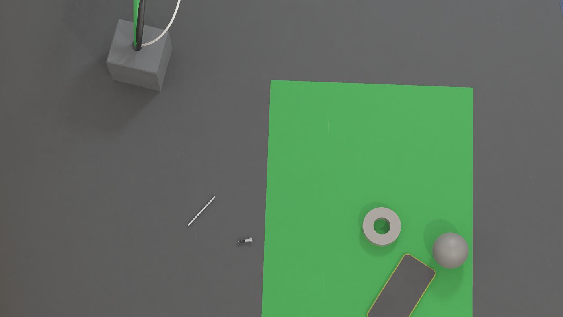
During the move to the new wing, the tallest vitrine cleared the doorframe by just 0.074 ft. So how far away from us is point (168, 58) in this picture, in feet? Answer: 8.9
